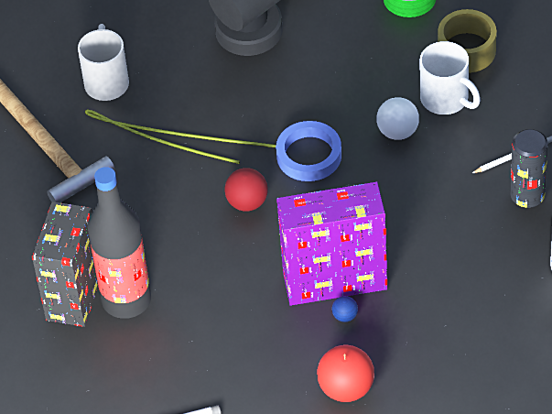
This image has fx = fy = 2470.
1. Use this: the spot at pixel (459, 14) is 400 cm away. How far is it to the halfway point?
200 cm
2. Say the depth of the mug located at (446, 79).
387 cm
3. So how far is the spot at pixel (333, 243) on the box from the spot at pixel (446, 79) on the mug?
40 cm
